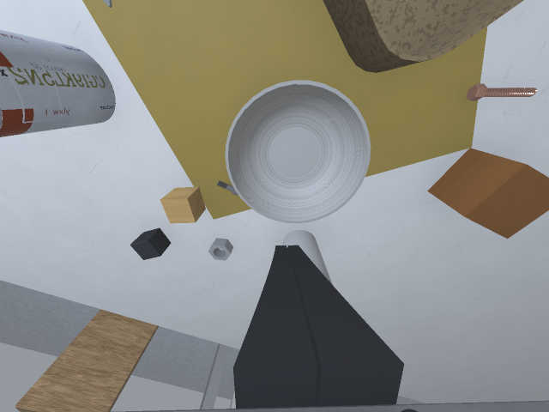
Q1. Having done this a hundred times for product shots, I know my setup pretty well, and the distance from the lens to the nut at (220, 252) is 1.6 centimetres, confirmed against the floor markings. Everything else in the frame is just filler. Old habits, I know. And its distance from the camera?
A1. About 32.3 centimetres, going by the photo. Is 1.6 centimetres a typo?

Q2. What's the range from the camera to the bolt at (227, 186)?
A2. 25.5 centimetres

